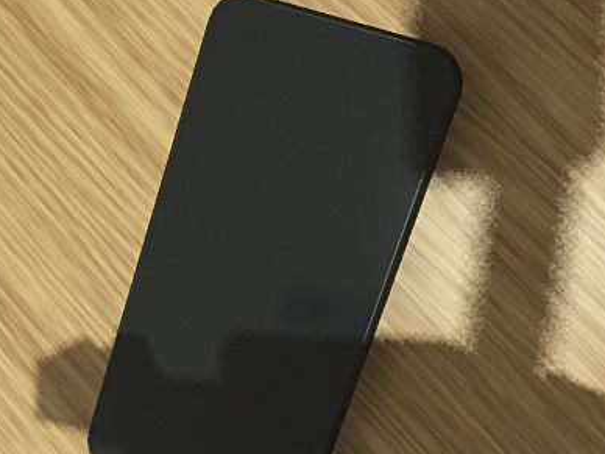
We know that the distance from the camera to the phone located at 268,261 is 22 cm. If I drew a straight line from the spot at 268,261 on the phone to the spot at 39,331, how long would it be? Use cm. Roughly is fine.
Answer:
9 cm
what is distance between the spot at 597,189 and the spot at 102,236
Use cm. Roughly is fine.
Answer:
15 cm
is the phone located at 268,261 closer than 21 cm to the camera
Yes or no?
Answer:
no
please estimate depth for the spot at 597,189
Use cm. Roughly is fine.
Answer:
20 cm
